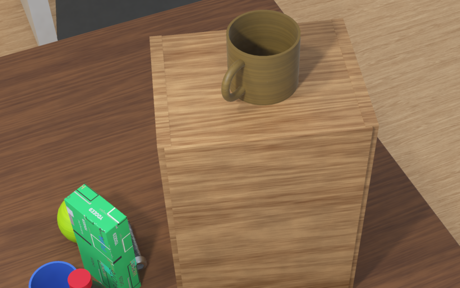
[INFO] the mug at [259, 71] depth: 0.9 m.
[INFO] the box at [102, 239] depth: 1.08 m.
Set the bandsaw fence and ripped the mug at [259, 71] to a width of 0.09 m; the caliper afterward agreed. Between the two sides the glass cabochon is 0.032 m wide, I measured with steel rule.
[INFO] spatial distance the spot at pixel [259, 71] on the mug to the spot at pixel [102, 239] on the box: 0.36 m.
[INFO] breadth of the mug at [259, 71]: 0.09 m.
